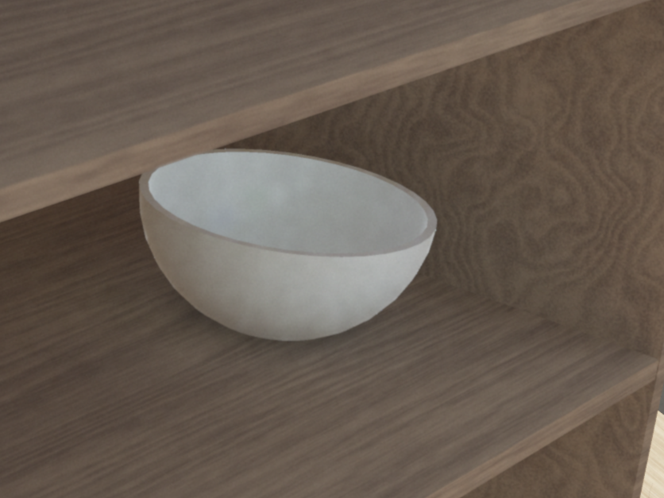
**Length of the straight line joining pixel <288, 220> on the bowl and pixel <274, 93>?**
27.5 centimetres

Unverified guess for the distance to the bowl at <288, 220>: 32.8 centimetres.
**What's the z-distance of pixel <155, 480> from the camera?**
73.7 centimetres

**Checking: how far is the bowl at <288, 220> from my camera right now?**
89.1 centimetres

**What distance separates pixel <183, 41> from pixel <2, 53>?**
5 centimetres

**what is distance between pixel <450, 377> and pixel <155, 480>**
13.2 centimetres

